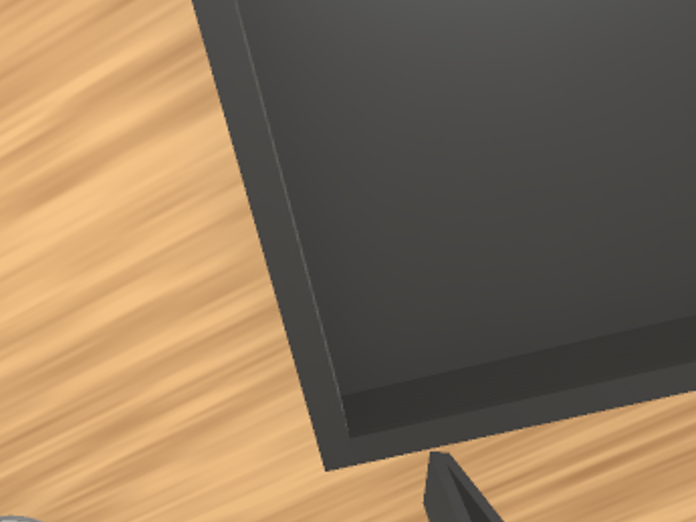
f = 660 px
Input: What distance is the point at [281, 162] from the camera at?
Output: Around 106 mm.
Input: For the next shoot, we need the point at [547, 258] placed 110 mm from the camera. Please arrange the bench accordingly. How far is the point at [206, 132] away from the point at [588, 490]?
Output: Around 103 mm.
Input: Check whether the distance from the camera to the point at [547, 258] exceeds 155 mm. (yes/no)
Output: No.
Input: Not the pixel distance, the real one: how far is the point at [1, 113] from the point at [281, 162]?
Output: Around 46 mm.
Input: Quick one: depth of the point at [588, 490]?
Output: Around 140 mm.
